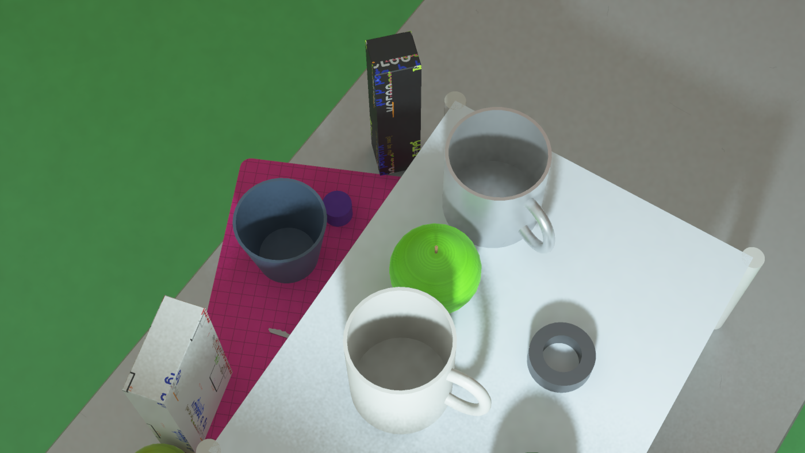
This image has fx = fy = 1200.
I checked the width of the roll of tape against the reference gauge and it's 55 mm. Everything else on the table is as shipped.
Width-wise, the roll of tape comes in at 55 mm.
